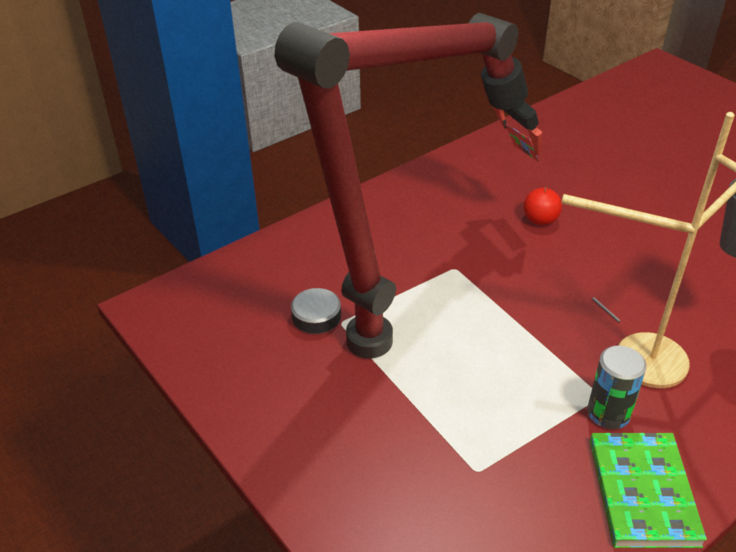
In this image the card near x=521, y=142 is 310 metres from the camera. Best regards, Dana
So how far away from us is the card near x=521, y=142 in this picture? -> 310 metres can't be right. It looks like about 1.522 metres.
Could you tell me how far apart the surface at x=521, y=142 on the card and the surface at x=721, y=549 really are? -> Close to 1.164 metres.
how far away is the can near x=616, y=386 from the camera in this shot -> Roughly 1.185 metres.
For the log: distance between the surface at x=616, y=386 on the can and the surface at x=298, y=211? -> Approximately 1.956 metres.
